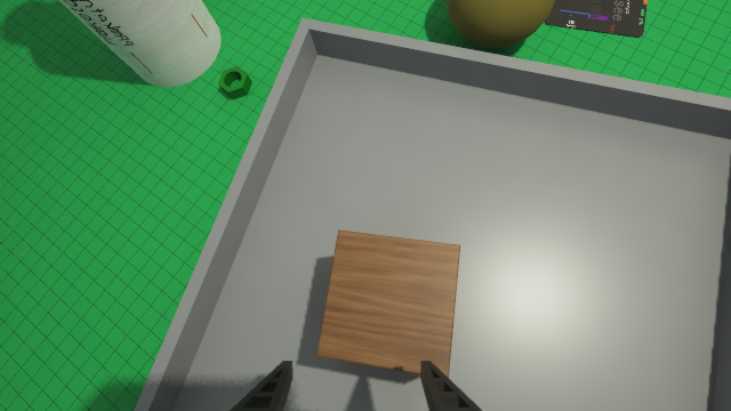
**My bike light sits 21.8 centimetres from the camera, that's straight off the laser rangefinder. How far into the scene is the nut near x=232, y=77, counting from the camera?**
25.4 centimetres.

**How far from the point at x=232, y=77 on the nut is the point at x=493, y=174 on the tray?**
16.6 centimetres.

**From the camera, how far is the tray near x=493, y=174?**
21.7 centimetres.

